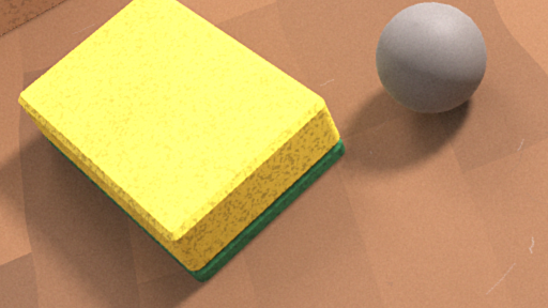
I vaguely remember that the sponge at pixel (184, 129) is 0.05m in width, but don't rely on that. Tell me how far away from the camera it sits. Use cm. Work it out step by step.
Real size ≈ 6.8 cm
Opposite edges: (111, 199), (250, 51)
Size in the image = √((250 - 111)² + (199 - 51)²) = 203 px
Focal length ≈ 1120 px
Distance from the camera = focal length · real size / size in the image = 1120 · 6.8 / 203 = 37.5 cm
